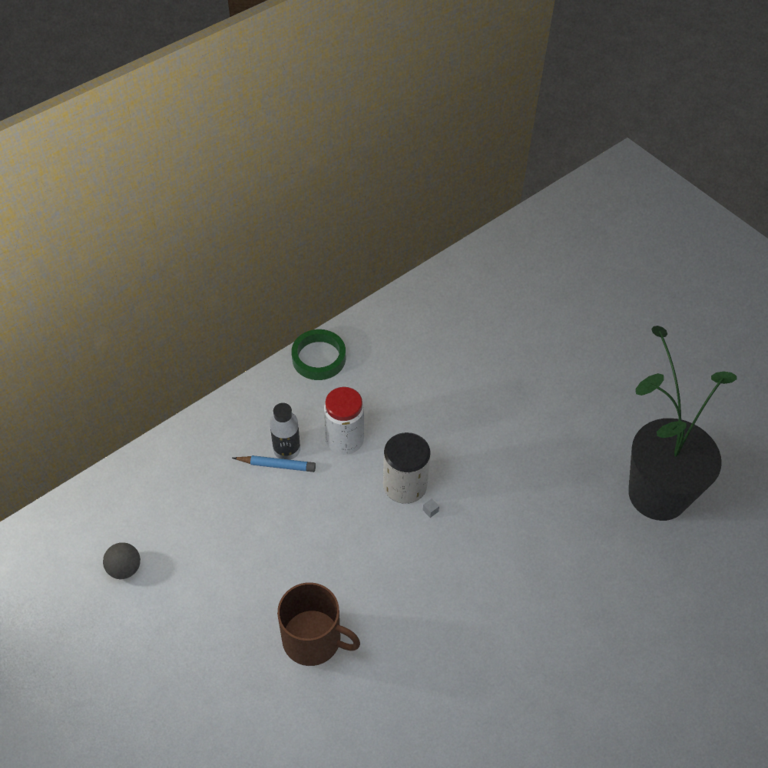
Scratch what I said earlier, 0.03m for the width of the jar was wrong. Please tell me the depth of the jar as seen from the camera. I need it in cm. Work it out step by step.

Actual size: about 6.3 cm
Opposite edges: (325, 420), (363, 420)
Apparent size = 363 - 325 = 38 px
Focal length: about 1030 px
Depth = focal length * actual size / apparent size = 1030 * 6.3 / 38 = 170.8 cm
